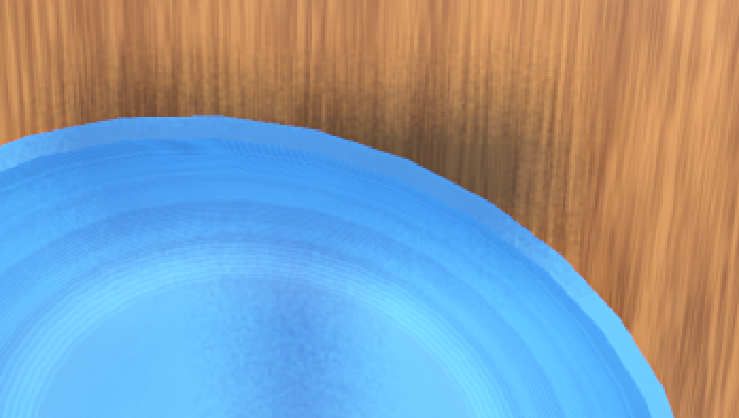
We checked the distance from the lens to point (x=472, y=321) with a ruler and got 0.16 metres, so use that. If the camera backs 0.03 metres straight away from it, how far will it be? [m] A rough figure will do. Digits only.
0.19

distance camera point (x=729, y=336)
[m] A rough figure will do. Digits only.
0.17

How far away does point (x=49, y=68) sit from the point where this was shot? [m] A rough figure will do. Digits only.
0.16

